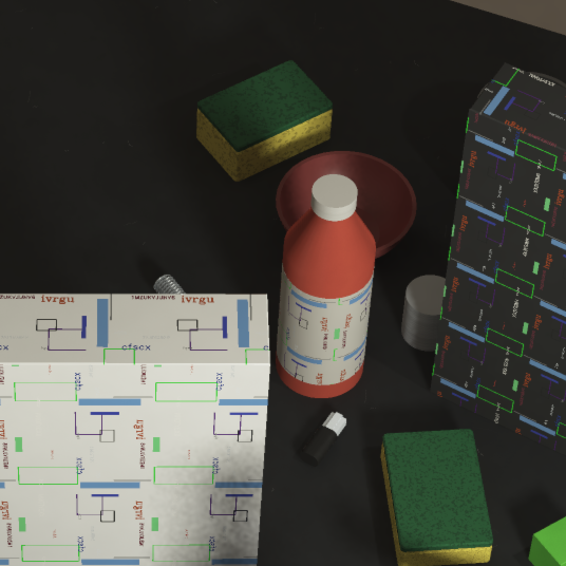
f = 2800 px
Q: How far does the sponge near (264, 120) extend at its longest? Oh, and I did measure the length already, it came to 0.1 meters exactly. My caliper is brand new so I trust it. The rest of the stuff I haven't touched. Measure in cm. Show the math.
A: Actual size: about 10.0 cm (from the question)
So the length is 10.0 cm.
